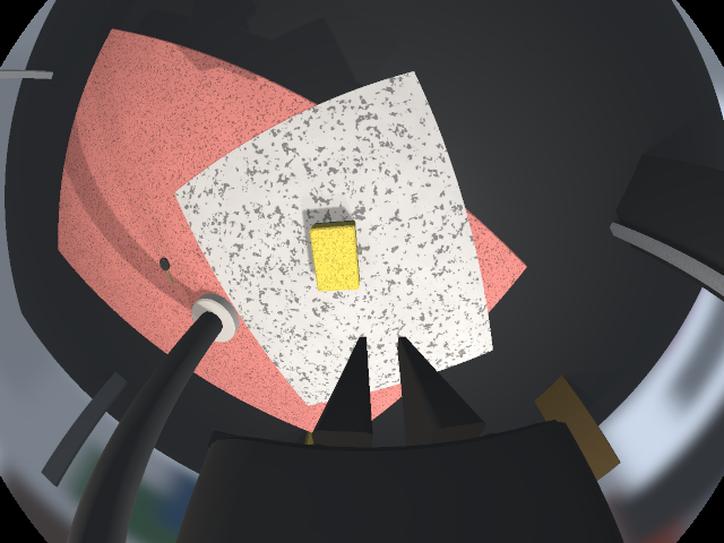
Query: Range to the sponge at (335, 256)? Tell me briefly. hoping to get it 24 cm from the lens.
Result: About 32.4 cm.
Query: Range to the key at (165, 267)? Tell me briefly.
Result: About 36.7 cm from the camera.
